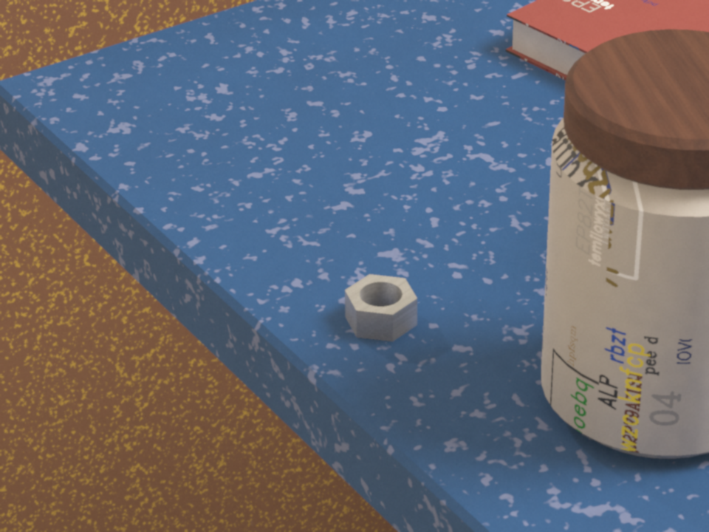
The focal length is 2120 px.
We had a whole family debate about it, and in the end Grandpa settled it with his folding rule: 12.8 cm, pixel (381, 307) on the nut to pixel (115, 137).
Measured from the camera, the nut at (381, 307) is 54.3 cm away.
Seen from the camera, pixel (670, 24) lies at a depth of 65.8 cm.
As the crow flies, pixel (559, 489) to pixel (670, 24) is 21.1 cm.
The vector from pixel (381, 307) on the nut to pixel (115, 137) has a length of 12.8 cm.
